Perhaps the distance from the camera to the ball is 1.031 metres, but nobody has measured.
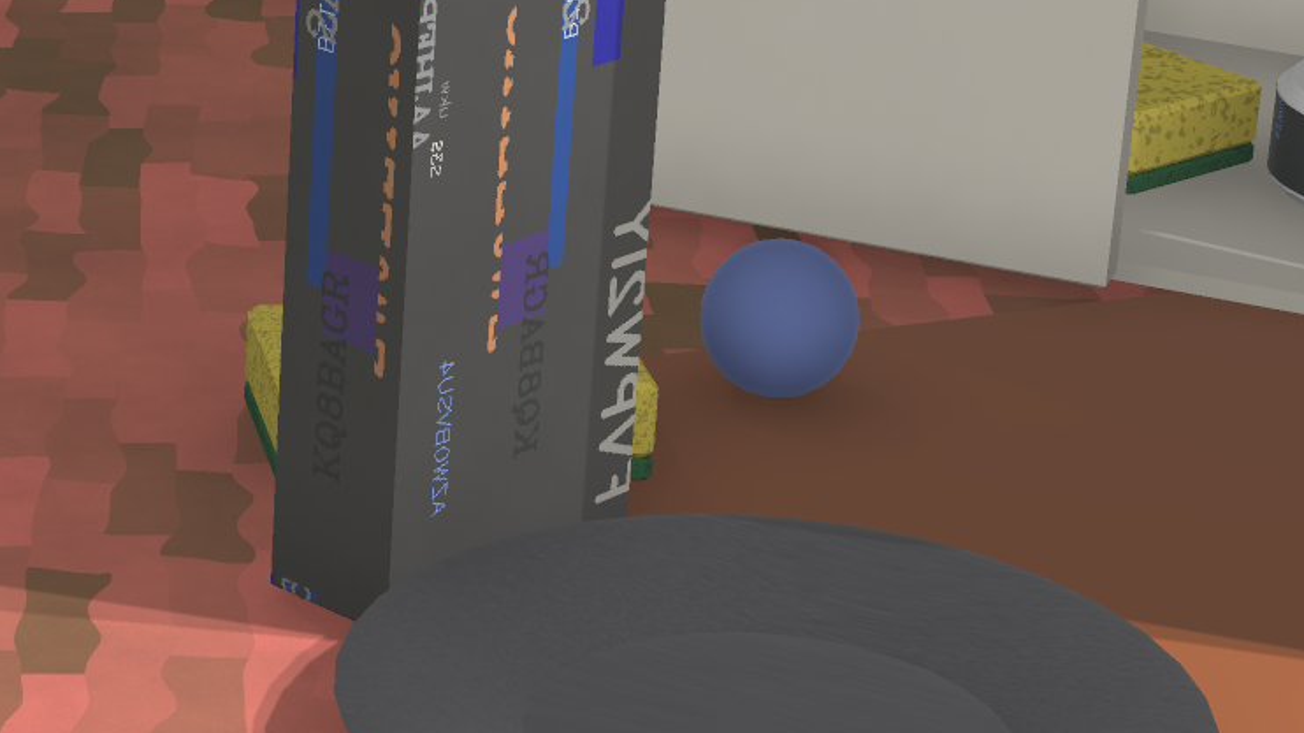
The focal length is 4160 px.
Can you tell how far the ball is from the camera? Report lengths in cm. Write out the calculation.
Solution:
True span ≈ 4.2 cm
Edges: (702, 318), (858, 318)
Apparent span = 858 − 702 = 156 px
Distance = focal length × true span / apparent span = 4160 × 4.2 / 156 = 112.0 cm
